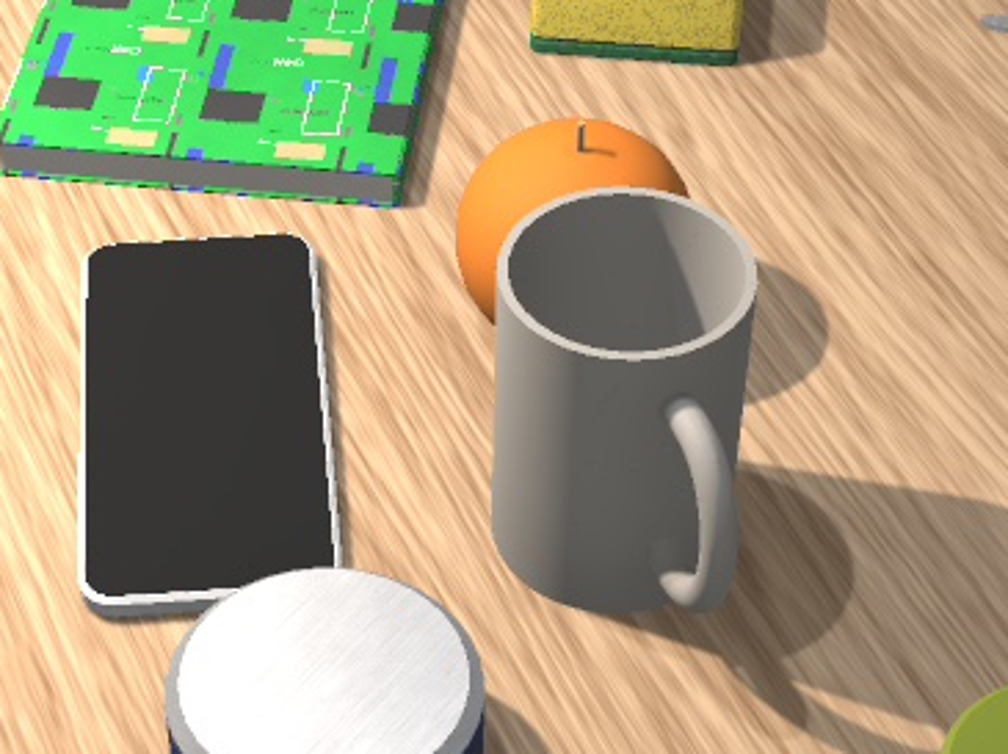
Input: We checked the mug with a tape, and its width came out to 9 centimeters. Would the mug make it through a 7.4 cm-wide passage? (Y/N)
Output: N.
